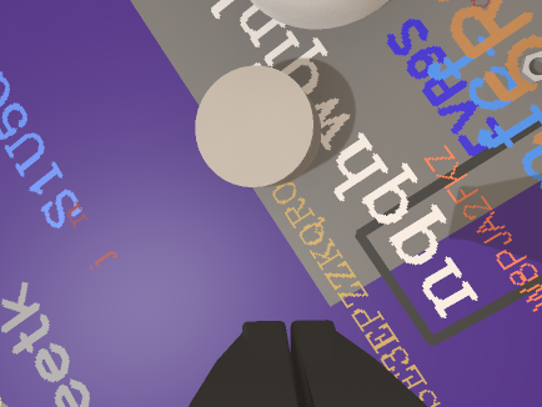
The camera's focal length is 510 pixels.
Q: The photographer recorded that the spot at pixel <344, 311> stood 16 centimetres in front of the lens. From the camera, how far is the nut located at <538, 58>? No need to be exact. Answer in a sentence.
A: The camera sees the nut located at <538, 58> at a depth of 14 centimetres.
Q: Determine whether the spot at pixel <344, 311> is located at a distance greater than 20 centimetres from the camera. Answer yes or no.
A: No
